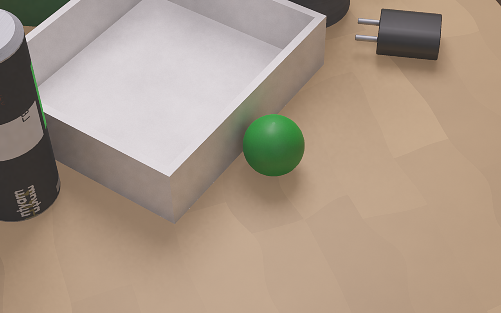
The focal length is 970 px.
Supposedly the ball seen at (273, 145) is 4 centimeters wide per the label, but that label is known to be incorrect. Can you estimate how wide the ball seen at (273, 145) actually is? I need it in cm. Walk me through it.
Distance ≈ 61.0 cm
Edge pixels: (242, 145), (304, 145)
Size in pixels = 304 − 242 = 62 px
True size = distance × size in pixels / focal length = 61.0 × 62 / 970 = 3.9 cm
